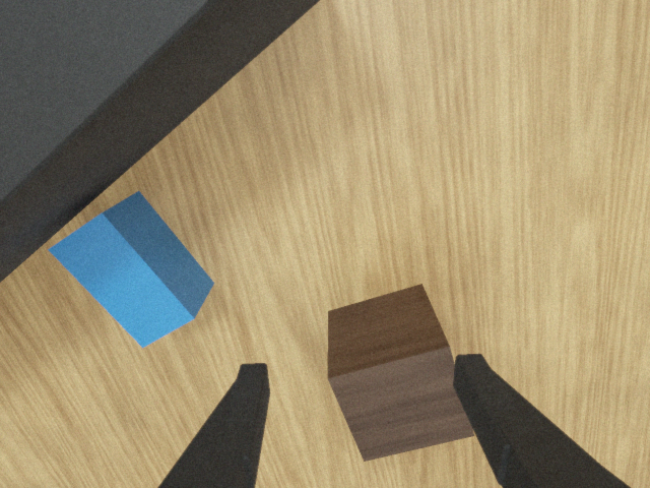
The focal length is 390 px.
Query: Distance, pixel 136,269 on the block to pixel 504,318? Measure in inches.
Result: ~7 in
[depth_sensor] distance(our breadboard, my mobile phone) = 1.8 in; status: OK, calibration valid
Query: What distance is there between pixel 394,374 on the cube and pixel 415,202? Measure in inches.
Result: ~3 in
